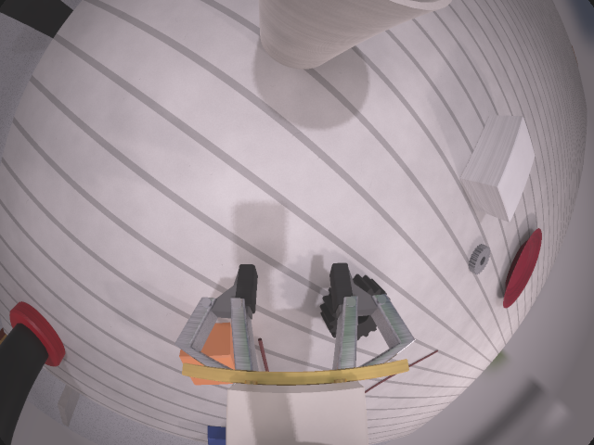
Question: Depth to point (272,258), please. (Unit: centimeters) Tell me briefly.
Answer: Estimated at 16.3 centimetres.

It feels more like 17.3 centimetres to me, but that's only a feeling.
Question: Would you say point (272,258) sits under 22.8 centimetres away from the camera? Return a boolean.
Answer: True

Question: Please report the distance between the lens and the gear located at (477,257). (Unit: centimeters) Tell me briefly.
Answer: That's 21.7 centimetres.

